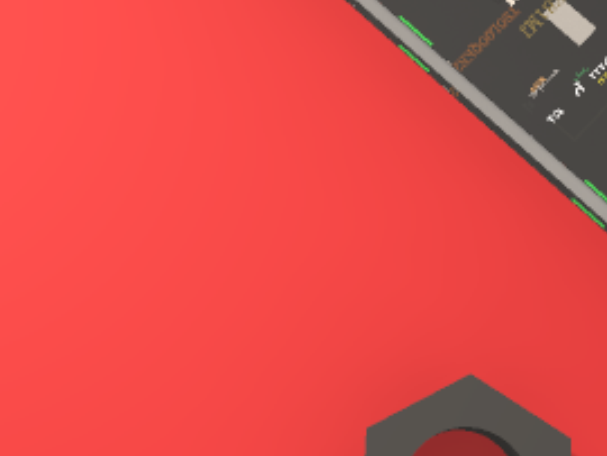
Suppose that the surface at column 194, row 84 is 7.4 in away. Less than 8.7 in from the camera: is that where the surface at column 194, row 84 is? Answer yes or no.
yes
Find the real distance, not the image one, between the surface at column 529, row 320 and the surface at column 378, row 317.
1 in
